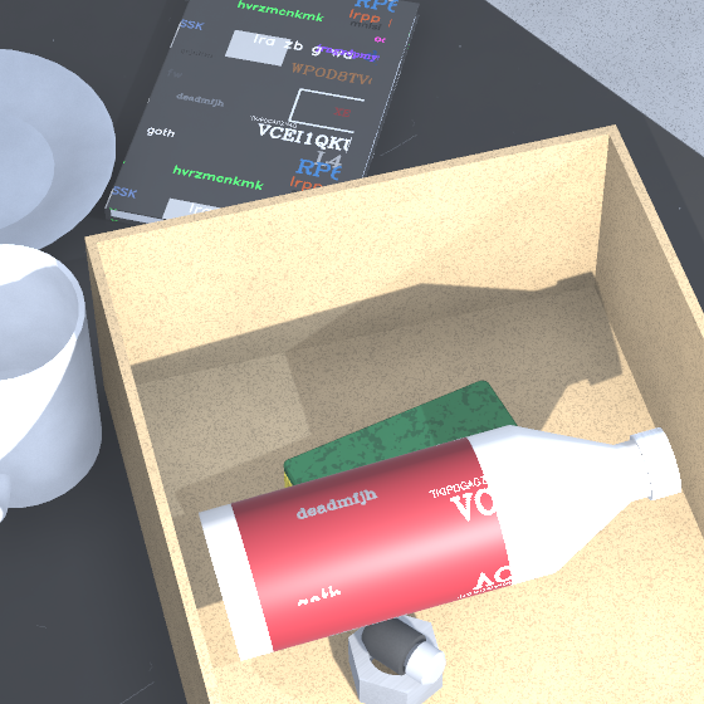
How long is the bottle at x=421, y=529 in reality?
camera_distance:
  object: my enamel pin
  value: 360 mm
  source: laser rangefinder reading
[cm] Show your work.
Depth ≈ 114.9 cm
Endpoints: (220, 586), (674, 458)
Size in the image = √((674 − 220)² + (586 − 458)²) = 472 px
Focal length ≈ 2630 px
Actual size = depth × size in the image / focal length = 114.9 × 472 / 2630 = 20.6 cm
